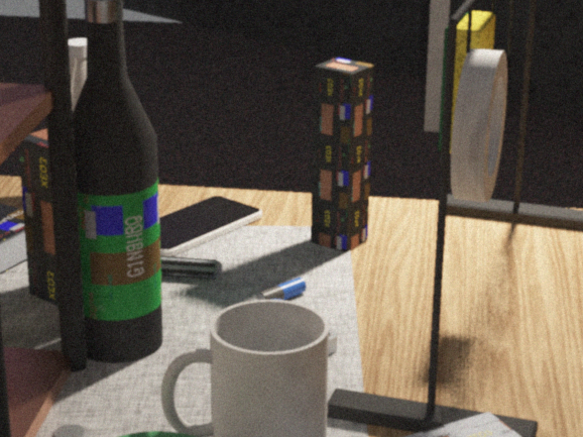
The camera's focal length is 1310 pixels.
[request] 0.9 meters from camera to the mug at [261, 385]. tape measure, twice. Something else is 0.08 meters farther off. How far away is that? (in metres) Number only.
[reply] 0.98
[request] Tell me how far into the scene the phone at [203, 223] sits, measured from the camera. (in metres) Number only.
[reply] 1.354
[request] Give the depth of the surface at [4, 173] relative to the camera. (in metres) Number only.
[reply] 3.869
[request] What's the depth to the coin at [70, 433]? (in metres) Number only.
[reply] 0.987
